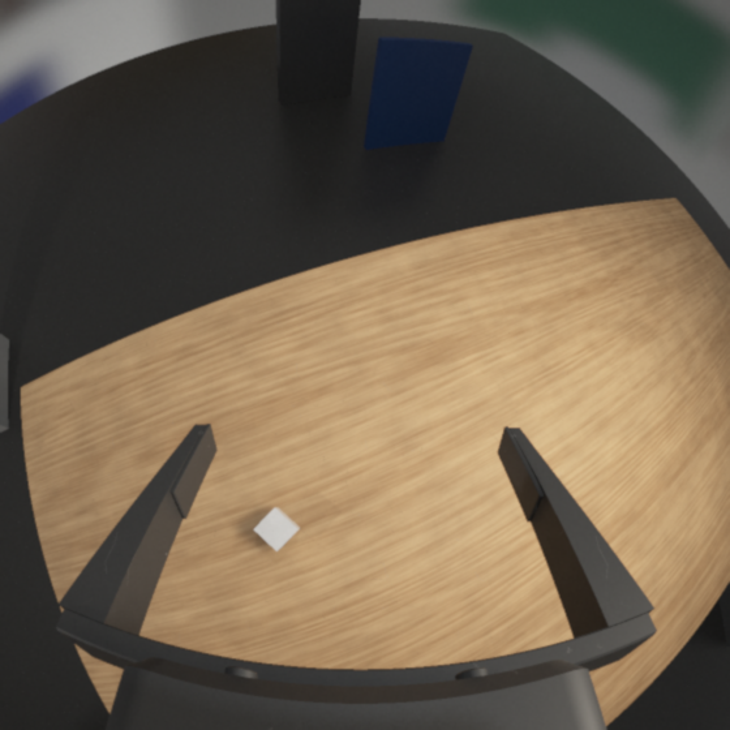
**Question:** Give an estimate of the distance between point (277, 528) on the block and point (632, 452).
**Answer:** roughly 18 inches

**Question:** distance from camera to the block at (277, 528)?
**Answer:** roughly 11.9 inches

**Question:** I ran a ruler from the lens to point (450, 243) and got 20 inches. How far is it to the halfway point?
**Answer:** 10 inches

